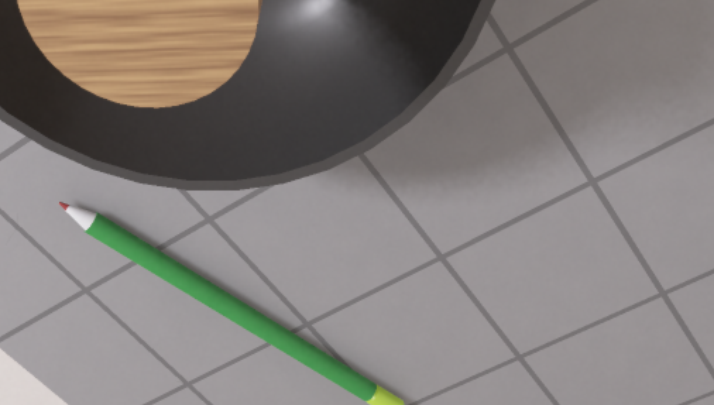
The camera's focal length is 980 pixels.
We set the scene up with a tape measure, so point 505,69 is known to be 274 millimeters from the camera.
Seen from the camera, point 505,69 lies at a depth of 274 millimeters.
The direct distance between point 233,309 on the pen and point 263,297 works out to 11 millimeters.
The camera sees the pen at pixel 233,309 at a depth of 317 millimeters.
